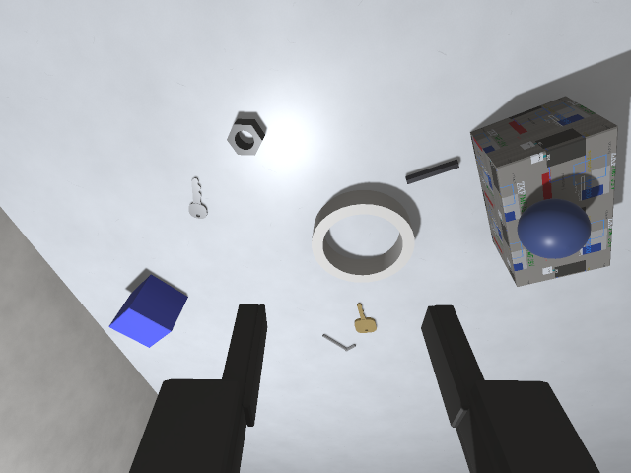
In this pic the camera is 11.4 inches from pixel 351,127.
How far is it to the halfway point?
5.7 inches

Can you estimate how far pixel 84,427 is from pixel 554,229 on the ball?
32.1 inches

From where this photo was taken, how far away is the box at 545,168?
9.1 inches

